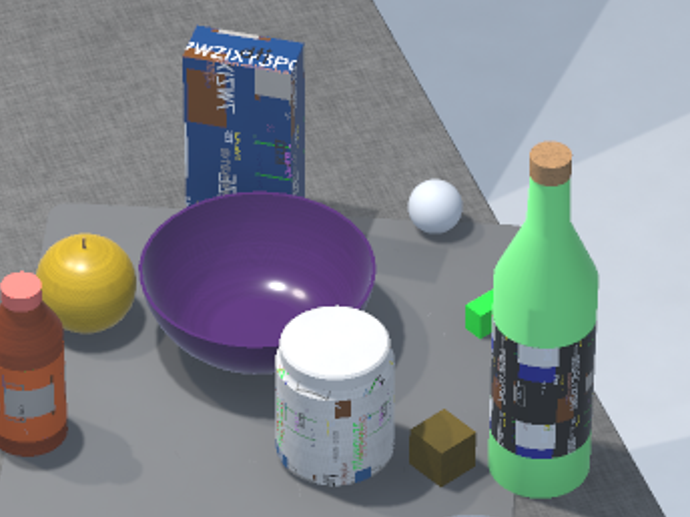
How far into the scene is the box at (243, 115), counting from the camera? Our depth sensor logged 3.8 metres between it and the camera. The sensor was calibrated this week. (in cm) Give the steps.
Distance from the camera ≈ 380.0 cm (your figure)
So the depth is 380.0 cm.
